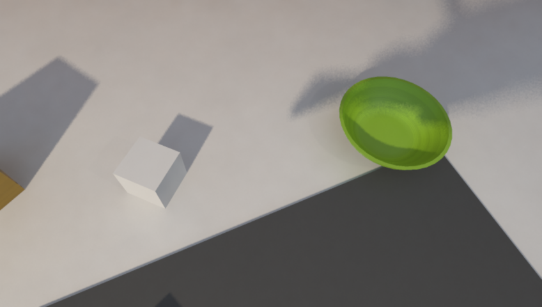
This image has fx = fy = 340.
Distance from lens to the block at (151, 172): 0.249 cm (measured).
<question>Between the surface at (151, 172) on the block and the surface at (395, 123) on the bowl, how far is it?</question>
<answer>~0.224 m</answer>
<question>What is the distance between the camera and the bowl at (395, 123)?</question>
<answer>~0.322 m</answer>
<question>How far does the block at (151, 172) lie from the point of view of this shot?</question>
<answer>About 0.249 m, going by the photo. Is 0.249 cm a typo?</answer>
